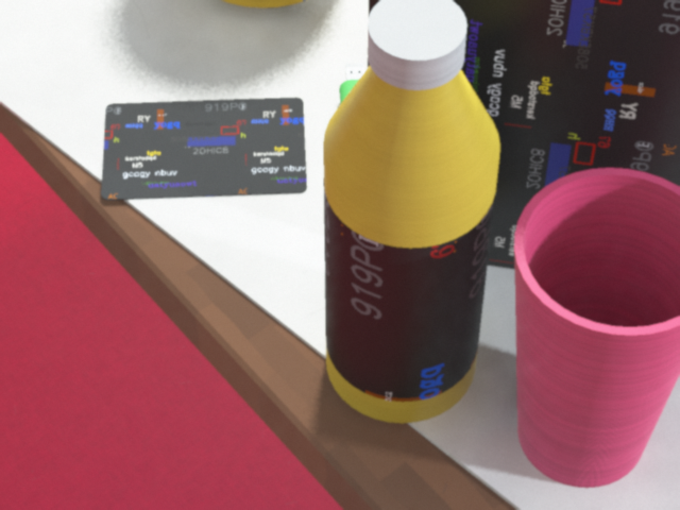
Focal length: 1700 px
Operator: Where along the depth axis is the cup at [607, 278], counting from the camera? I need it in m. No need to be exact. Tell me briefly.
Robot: The z-distance from the camera to the cup at [607, 278] is 0.6 meters.
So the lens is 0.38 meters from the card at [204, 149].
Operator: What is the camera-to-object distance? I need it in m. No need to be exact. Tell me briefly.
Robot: The z-distance from the camera to the card at [204, 149] is 0.38 meters.
